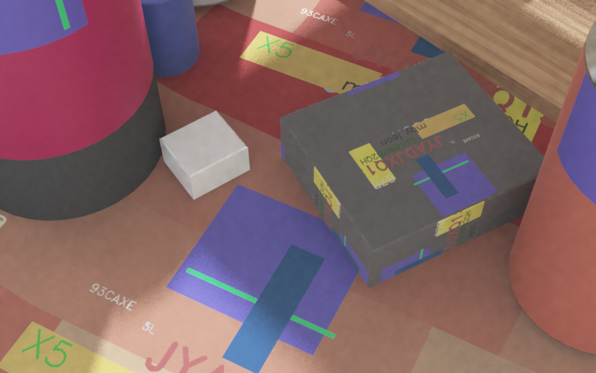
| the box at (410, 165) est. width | 8.8 cm |
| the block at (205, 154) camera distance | 34.9 cm |
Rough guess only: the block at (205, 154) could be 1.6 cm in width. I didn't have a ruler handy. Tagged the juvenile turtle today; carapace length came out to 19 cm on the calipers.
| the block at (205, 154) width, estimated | 3.2 cm |
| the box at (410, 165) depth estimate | 33.1 cm |
